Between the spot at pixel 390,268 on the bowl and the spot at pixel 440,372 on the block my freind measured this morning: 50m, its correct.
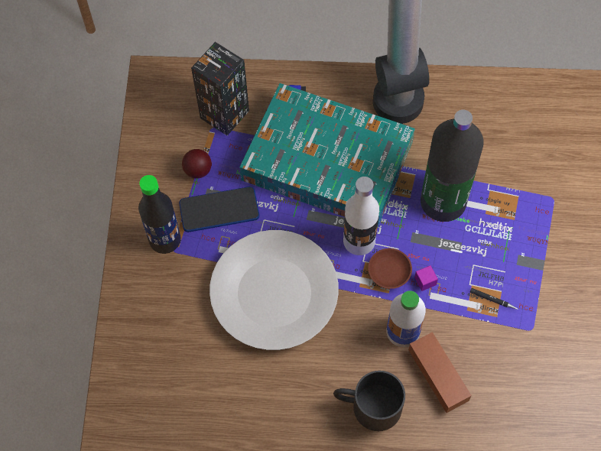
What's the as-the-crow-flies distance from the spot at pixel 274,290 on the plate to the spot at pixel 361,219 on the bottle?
0.23m
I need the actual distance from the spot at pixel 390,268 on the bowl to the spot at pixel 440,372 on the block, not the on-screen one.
50m can't be right. It looks like about 0.22m.
